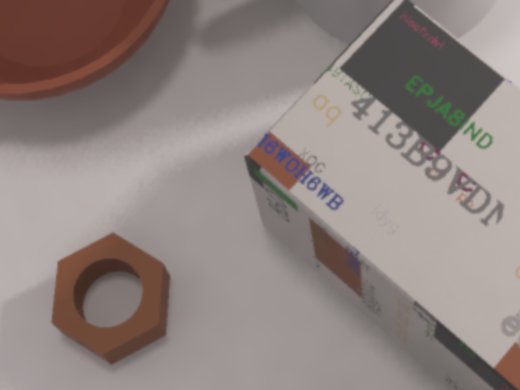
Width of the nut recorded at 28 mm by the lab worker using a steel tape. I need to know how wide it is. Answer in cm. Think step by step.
Real size: about 2.8 cm, as given
There's nothing to calculate: the width is 2.8 cm.
